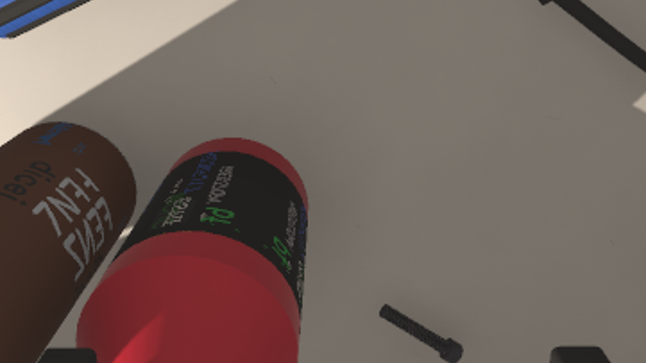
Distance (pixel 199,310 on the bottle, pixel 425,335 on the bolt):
14 centimetres
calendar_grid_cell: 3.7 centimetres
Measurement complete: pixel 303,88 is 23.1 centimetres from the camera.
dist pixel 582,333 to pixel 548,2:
14.3 centimetres
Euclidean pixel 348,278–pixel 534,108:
10 centimetres
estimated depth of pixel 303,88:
23.1 centimetres
